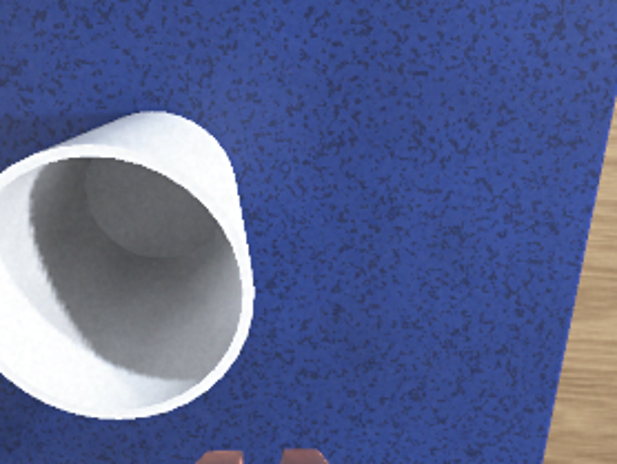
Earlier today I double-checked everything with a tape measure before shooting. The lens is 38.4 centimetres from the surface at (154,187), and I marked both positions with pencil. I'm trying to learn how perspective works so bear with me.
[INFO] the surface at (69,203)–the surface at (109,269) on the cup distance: 3.1 centimetres
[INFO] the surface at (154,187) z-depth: 38.4 centimetres
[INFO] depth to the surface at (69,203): 36.8 centimetres
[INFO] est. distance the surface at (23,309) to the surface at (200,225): 9.4 centimetres
